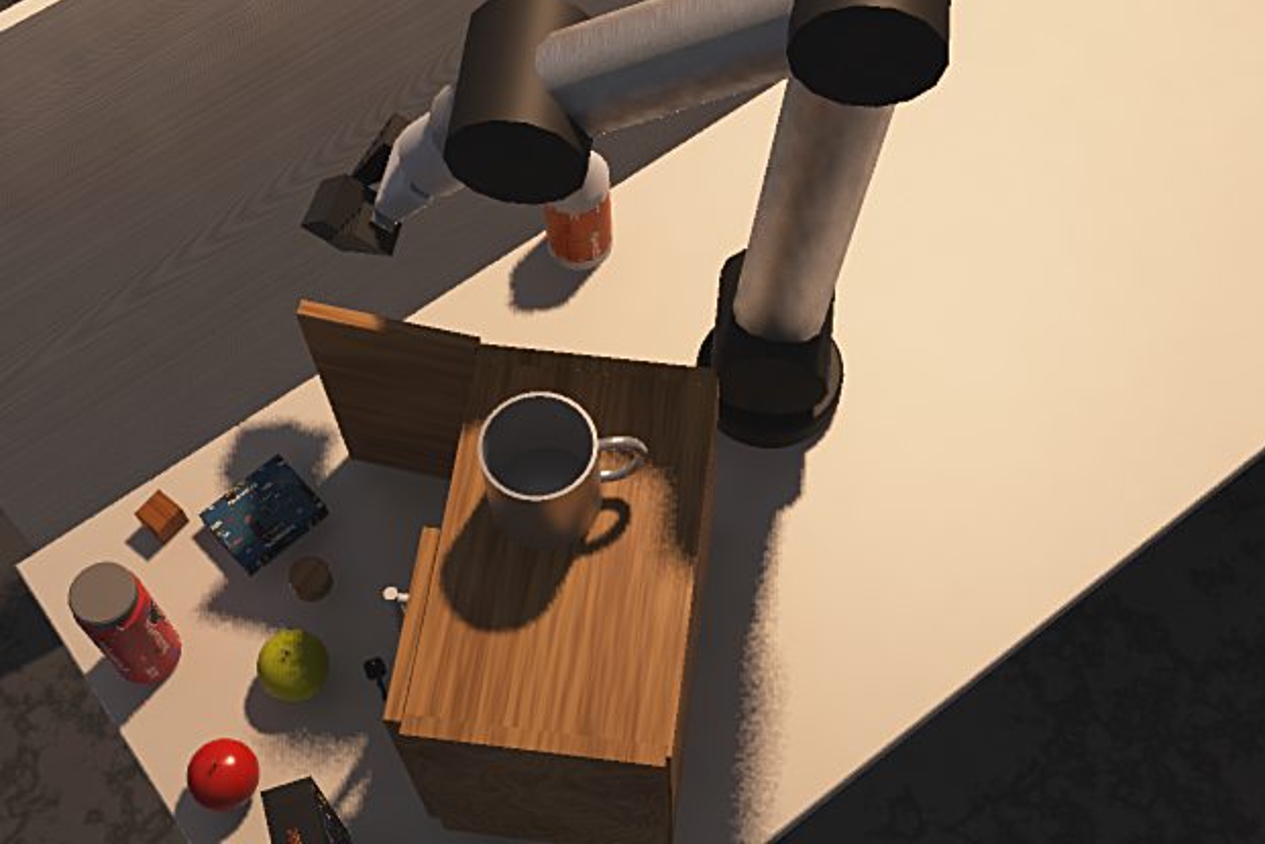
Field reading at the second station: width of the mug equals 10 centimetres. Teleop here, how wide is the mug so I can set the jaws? 10 centimetres
